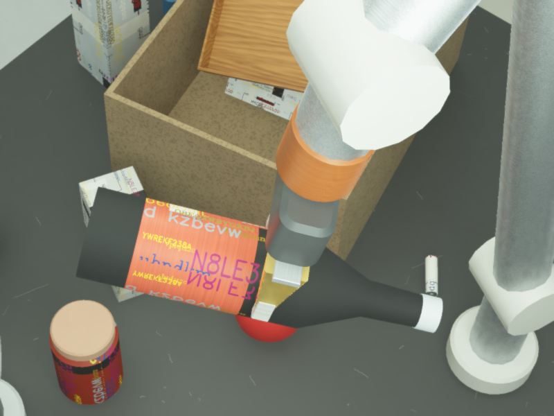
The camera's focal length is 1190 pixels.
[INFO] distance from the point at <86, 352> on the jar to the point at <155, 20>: 0.583 m
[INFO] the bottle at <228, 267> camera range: 0.95 m
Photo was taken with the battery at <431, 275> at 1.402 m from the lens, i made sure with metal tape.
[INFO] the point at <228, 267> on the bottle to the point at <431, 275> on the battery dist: 0.505 m
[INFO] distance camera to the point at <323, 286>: 0.963 m
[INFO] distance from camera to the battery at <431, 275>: 1.402 m
